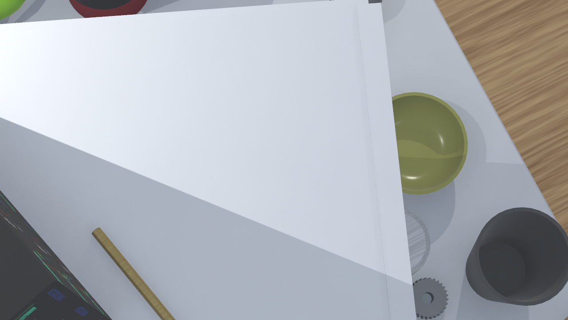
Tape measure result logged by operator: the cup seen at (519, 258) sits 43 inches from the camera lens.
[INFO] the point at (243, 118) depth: 26 inches
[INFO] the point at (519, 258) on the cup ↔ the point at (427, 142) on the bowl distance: 5 inches
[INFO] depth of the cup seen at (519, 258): 43 inches
